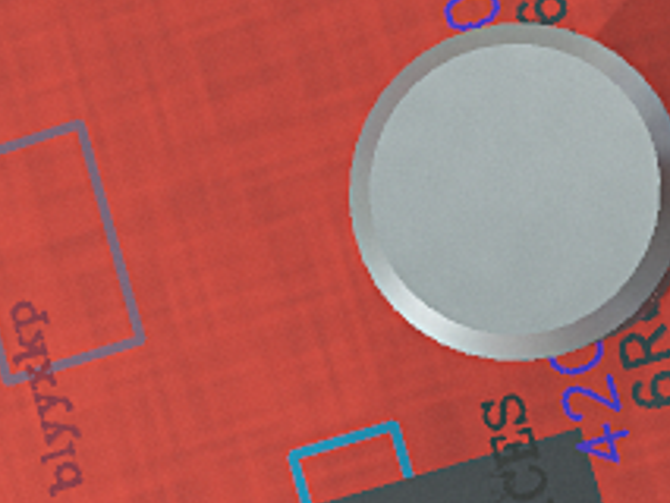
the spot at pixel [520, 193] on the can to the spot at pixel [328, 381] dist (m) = 0.15
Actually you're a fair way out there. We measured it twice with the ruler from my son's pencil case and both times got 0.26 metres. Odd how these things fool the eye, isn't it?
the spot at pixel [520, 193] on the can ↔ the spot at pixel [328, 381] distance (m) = 0.26
